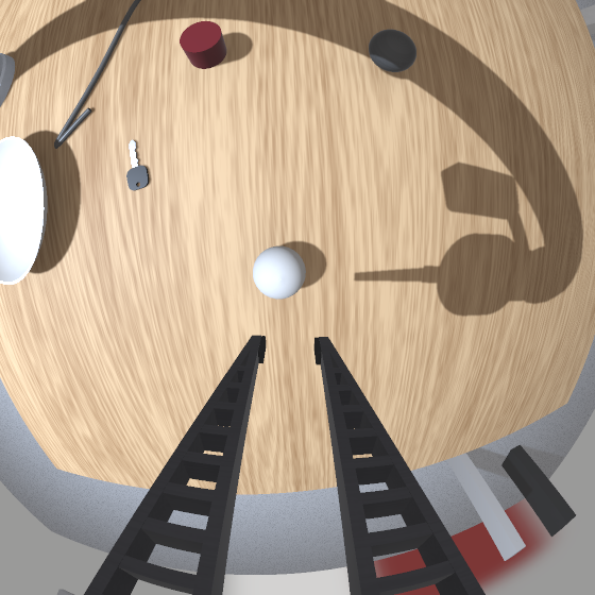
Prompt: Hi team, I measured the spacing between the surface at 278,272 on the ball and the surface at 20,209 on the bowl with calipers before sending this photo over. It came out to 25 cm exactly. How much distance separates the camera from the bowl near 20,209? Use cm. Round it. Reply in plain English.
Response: 15 cm from the camera.

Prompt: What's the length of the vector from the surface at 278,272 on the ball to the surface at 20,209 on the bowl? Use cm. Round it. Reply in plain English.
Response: The stated value is 25 cm.

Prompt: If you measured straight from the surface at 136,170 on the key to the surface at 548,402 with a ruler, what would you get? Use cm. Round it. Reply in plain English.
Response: It comes to 62 cm.

